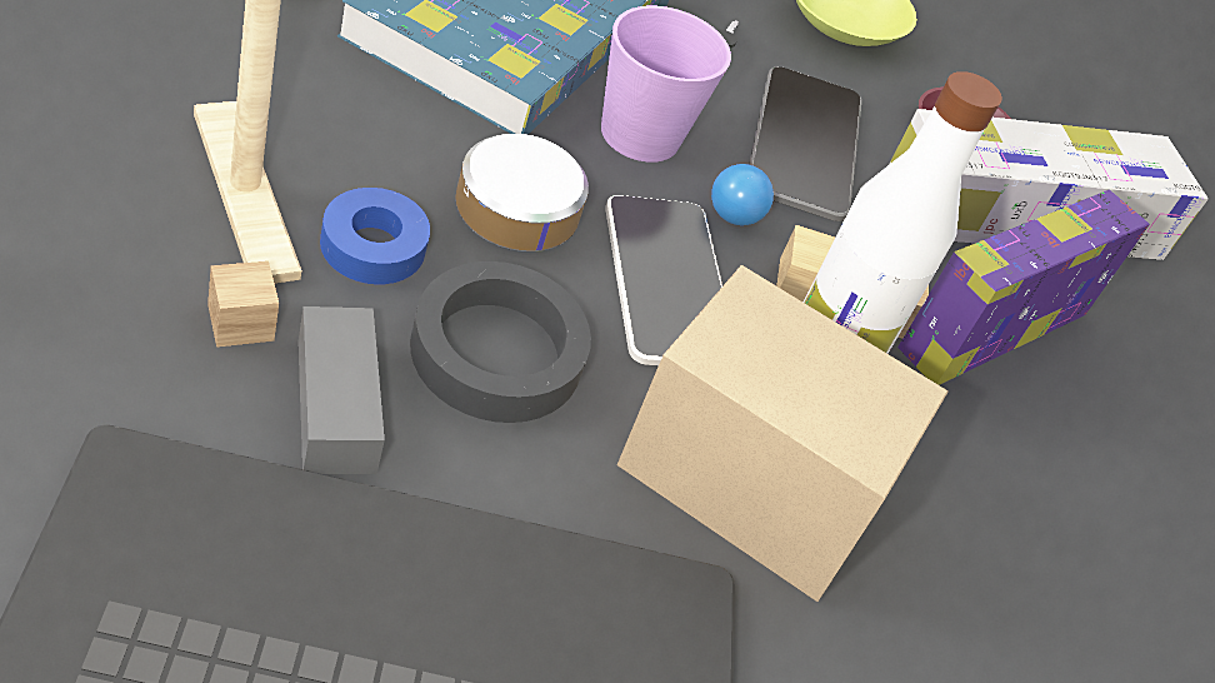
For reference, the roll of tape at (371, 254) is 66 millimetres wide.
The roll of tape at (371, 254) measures 66 millimetres across.
